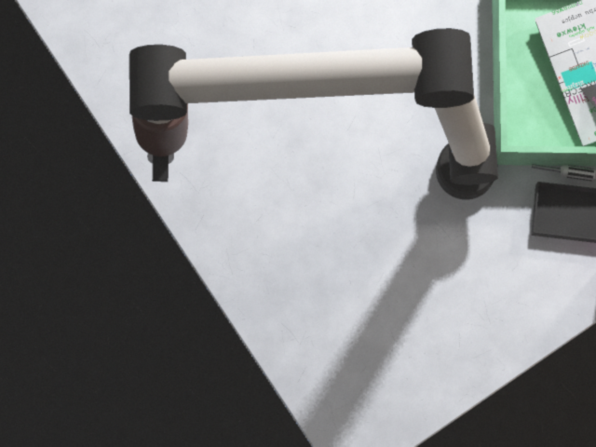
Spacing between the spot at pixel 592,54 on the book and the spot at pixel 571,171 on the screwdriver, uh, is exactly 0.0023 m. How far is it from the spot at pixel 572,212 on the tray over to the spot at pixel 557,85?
0.2 m
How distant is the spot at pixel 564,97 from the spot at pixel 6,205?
1.18 m
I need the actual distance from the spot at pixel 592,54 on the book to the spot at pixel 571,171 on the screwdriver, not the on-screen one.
It looks closer to 0.18 m, so I'd double-check that 0.0023 m.
